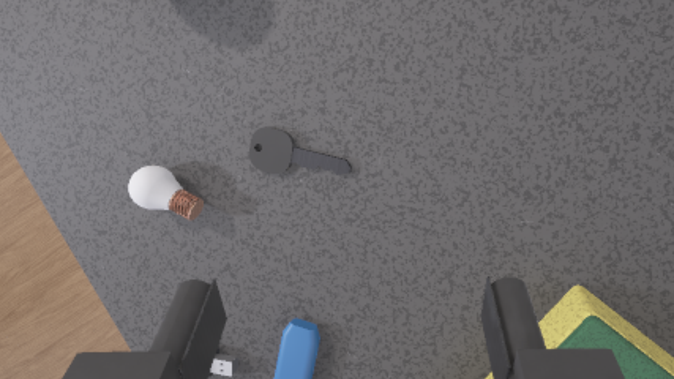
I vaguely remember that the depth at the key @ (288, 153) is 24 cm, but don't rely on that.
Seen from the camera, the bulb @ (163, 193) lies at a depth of 24 cm.
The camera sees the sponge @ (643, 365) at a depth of 17 cm.
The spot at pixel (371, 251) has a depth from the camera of 24 cm.
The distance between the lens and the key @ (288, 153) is 23 cm.
